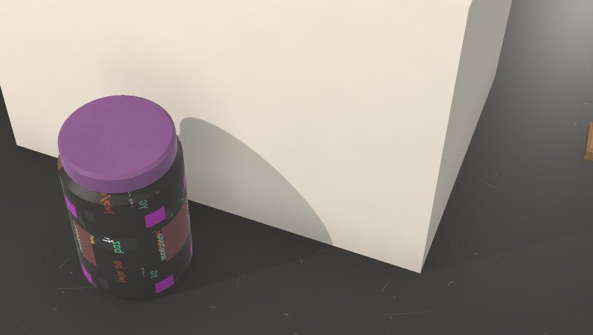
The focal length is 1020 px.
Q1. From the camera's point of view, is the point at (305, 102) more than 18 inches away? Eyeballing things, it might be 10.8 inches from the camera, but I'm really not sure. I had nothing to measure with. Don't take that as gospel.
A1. Yep.

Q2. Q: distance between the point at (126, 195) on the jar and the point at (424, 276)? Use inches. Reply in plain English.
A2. I'd say 8.1 inches.

